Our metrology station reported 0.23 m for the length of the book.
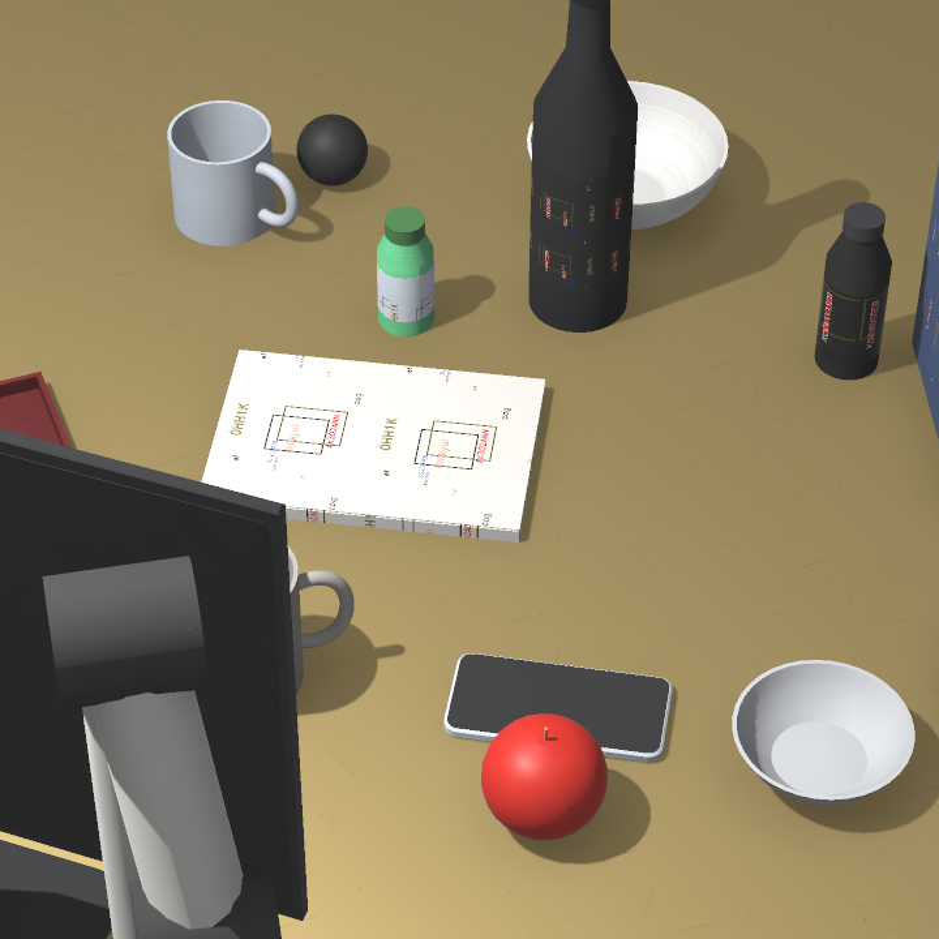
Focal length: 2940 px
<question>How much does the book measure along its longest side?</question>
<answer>0.23 m.</answer>
